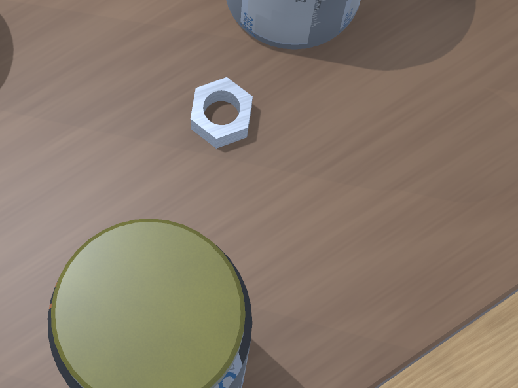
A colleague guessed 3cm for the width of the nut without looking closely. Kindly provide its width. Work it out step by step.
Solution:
Distance from the camera ≈ 71.4 cm
Edges: (192, 108), (249, 117)
Span in pixels = √((249 - 192)² + (117 - 108)²) = 58 px
Focal length ≈ 1290 px
True span = distance from the camera × span in pixels / focal length = 71.4 × 58 / 1290 = 3.2 cm
